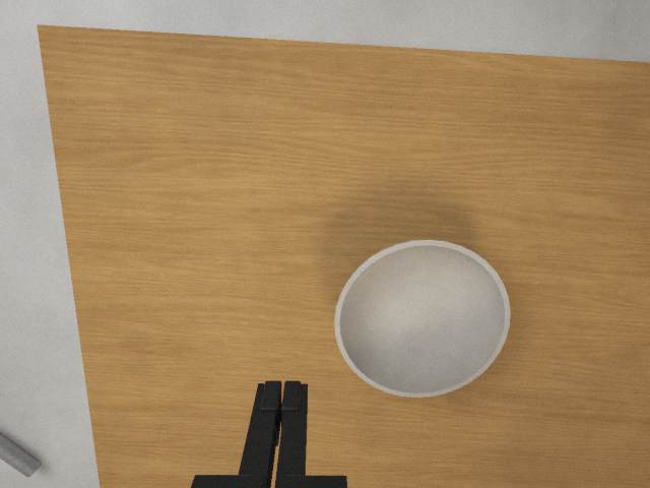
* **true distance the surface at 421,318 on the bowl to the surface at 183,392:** 17.1 cm
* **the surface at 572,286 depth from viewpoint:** 24 cm
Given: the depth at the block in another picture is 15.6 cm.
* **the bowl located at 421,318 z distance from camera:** 24.4 cm
